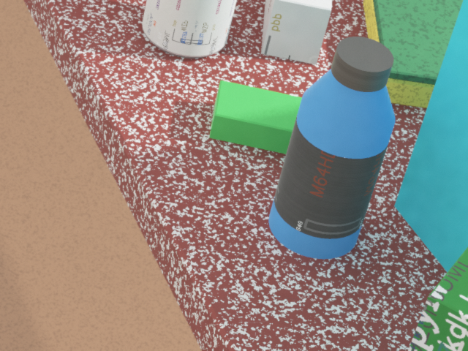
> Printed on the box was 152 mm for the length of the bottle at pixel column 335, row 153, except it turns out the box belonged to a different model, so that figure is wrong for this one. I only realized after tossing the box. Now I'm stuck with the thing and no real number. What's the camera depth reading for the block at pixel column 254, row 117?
The camera is 1000 mm from the block at pixel column 254, row 117.
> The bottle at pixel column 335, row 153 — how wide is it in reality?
That'd be about 50 mm.
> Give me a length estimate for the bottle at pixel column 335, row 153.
Roughly 127 mm.
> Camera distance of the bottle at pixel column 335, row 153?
That's 901 mm.
